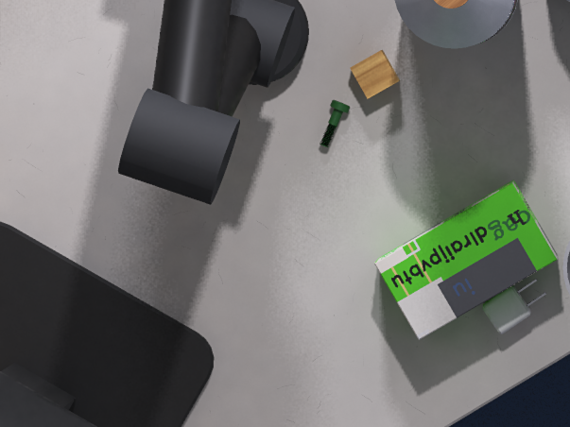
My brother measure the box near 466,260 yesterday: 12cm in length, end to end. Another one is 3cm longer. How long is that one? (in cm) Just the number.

15

